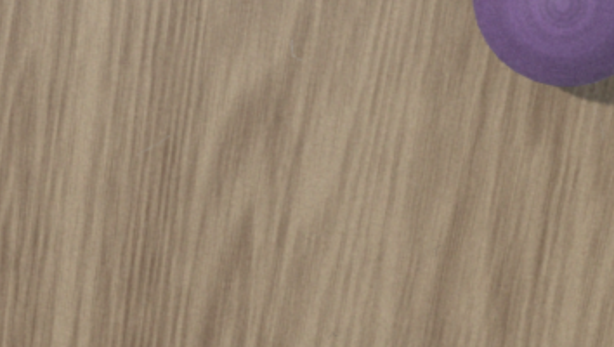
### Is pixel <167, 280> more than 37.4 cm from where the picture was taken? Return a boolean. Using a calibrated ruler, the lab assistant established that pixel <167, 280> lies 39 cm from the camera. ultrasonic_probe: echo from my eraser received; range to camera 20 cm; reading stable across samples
true

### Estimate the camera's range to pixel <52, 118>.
38.6 cm.

